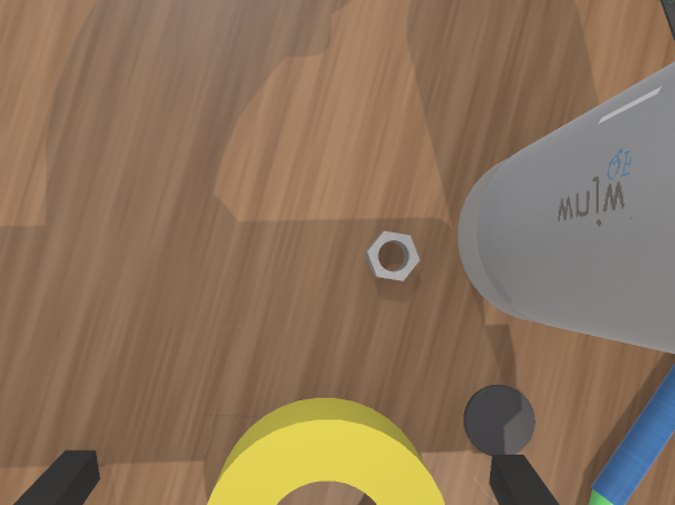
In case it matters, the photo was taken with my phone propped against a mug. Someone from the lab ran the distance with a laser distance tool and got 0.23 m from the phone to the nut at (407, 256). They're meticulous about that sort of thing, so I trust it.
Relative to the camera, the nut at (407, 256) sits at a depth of 0.23 m.
